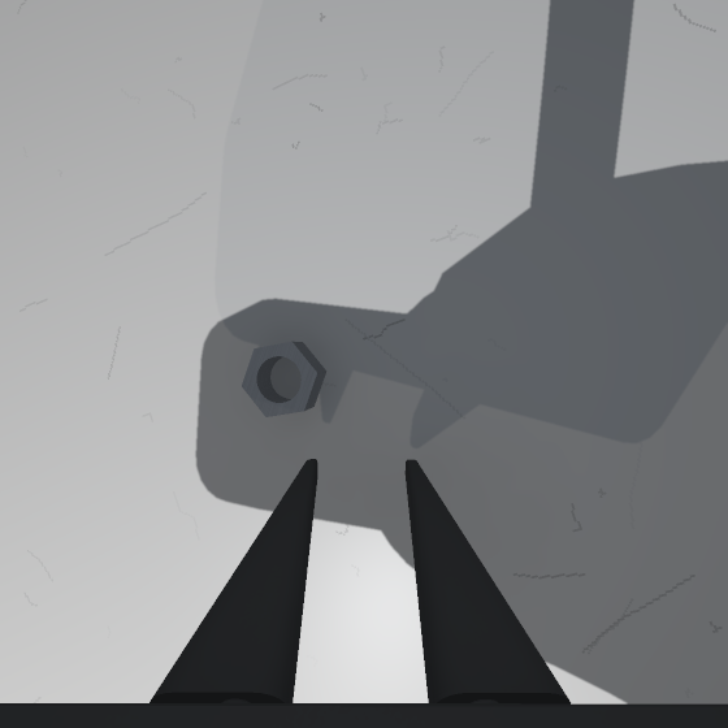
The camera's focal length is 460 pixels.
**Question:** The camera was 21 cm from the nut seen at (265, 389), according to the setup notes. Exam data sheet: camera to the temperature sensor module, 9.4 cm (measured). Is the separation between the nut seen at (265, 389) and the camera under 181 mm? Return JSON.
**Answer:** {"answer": false}

